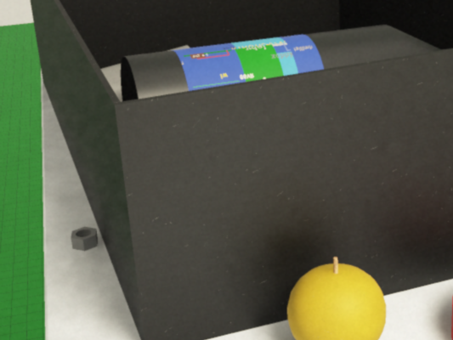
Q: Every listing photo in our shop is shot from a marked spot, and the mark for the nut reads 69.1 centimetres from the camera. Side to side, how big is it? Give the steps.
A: Depth = 69.1 cm (from the question)
Endpoints: (71, 238), (97, 238)
Apparent size = 97 - 71 = 26 px
Focal length: about 880 px
Real size = depth * apparent size / focal length = 69.1 * 26 / 880 = 2.0 cm
